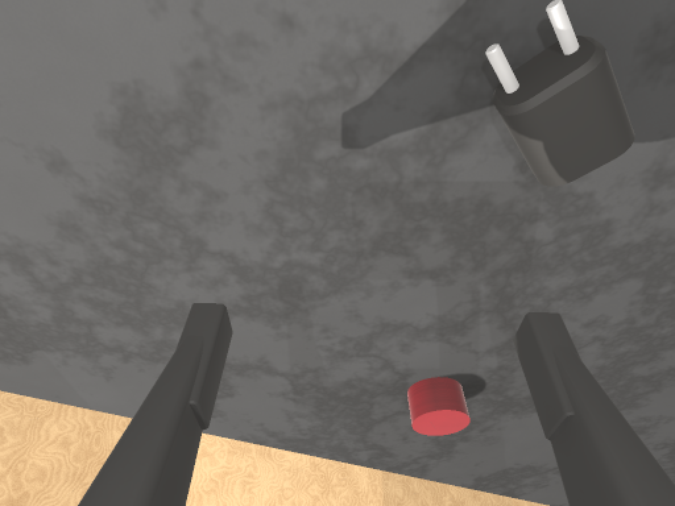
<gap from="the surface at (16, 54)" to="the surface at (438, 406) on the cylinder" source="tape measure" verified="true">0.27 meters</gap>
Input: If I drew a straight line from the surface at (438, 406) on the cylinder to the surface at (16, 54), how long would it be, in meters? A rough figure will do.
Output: It's 0.27 meters.
